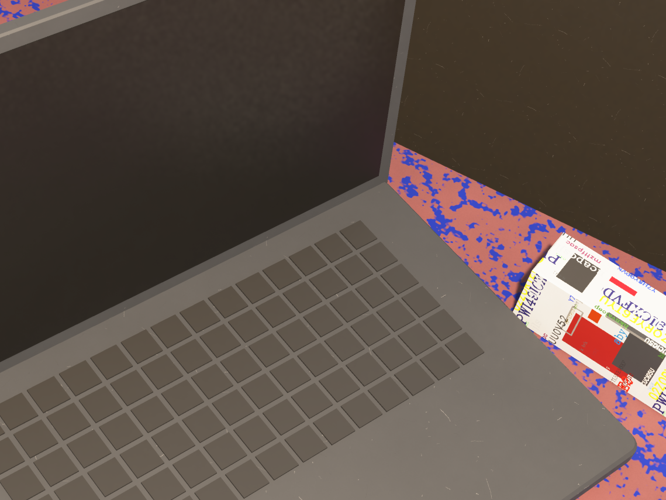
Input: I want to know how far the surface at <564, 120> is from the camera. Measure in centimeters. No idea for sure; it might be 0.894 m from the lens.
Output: I'd say 115.5 cm.
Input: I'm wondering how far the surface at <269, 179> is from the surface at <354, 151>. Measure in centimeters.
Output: It's about 6.4 cm.
